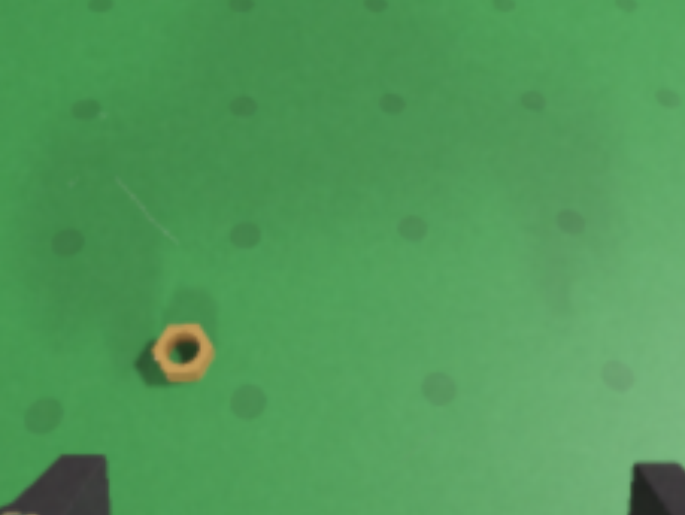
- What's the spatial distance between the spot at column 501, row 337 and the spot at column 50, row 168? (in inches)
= 5.6
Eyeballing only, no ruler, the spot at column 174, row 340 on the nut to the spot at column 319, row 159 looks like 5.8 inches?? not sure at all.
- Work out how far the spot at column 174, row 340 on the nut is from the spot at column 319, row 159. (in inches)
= 2.9
